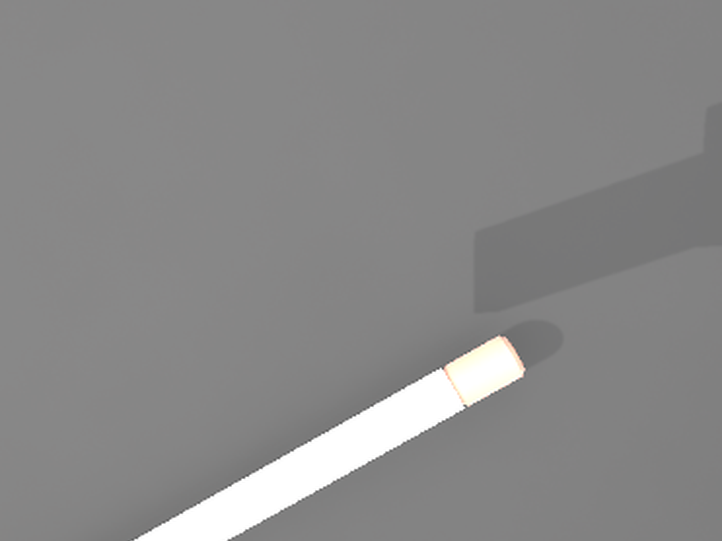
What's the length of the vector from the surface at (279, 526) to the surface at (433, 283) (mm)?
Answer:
63 mm
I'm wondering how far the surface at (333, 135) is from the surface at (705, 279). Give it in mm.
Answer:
83 mm
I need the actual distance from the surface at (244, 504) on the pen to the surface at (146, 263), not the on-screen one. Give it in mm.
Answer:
54 mm
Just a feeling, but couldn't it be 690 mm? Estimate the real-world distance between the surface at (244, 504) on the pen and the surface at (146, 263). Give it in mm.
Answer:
54 mm
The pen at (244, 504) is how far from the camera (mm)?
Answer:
190 mm
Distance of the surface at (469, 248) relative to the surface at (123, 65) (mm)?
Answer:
79 mm
